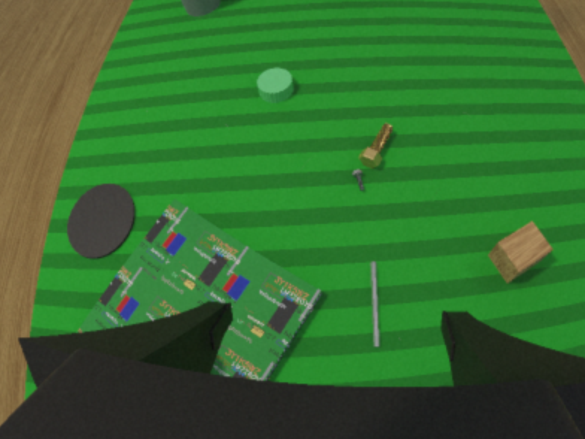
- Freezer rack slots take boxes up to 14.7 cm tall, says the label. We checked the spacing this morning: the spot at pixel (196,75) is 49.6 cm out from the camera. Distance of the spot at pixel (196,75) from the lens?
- 49.6 cm
